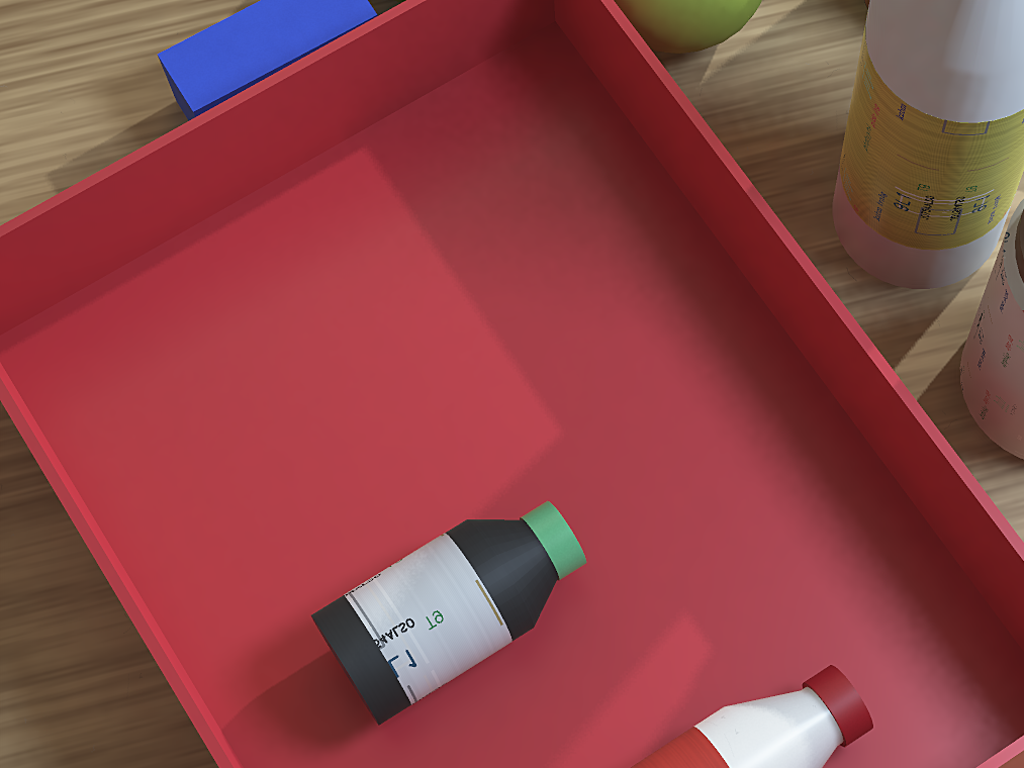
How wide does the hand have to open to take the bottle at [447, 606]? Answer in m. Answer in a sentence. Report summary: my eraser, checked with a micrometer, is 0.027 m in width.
For the bottle at [447, 606], the width is 0.05 m.
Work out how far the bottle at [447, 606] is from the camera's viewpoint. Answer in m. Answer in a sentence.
Measured from the camera, the bottle at [447, 606] is 0.836 m away.
